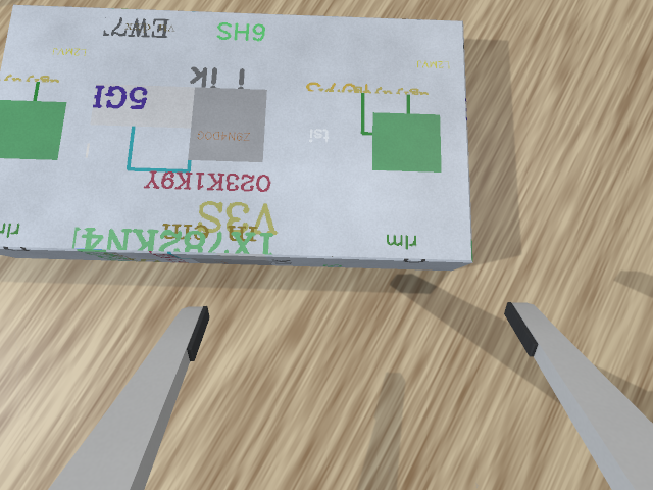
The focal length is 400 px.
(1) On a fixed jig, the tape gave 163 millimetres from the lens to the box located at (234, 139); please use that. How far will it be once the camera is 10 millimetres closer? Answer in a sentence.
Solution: That comes to 153 millimetres.
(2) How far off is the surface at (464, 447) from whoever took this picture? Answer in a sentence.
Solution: The depth is 168 millimetres.
